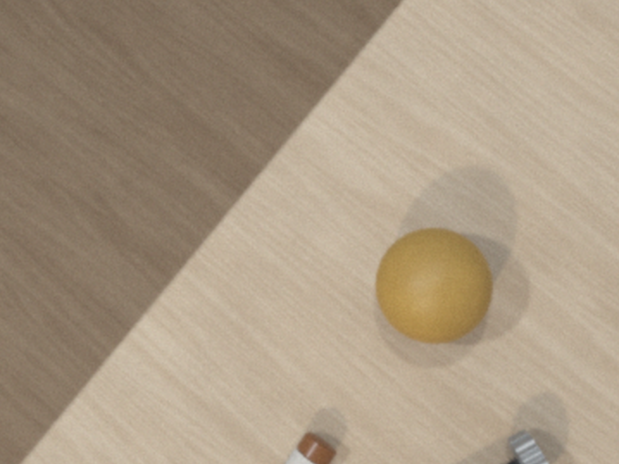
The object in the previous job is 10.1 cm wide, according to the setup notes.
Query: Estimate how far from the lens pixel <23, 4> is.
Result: 137 cm
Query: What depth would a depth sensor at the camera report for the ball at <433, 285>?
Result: 38.3 cm
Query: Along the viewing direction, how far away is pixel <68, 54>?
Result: 135.4 cm
